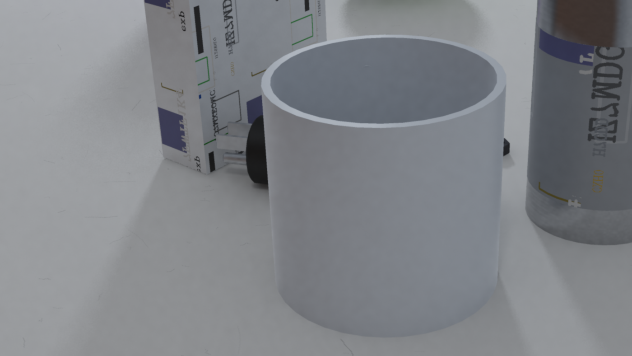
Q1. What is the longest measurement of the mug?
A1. around 0.111 meters

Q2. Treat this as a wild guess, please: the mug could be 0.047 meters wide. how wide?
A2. around 0.078 meters

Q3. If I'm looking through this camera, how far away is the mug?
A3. around 0.32 meters

